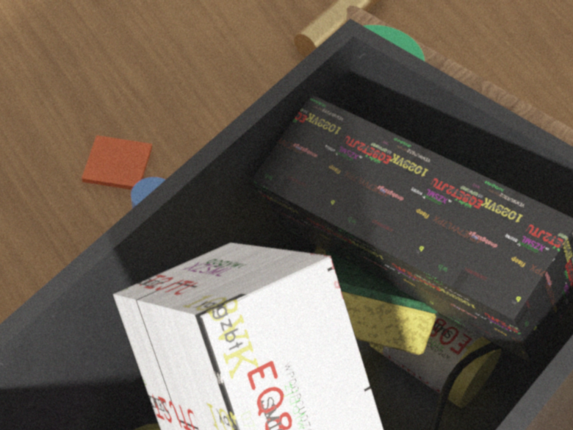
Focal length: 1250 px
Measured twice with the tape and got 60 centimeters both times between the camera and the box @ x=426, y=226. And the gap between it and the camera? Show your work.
Depth ~ 60.0 cm (from the question)
Answer: 60.0 cm
